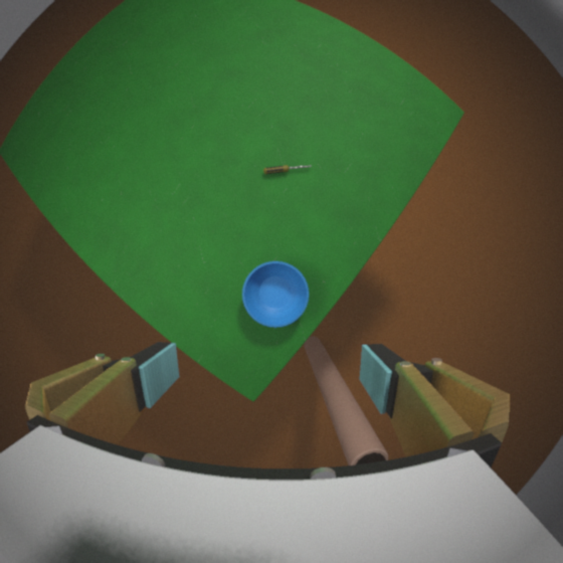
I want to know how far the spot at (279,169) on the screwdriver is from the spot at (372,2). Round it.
2.4 metres.
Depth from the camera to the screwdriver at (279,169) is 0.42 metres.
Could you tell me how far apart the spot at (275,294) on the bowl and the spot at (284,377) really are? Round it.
1.07 metres.
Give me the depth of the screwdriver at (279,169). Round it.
0.42 metres.
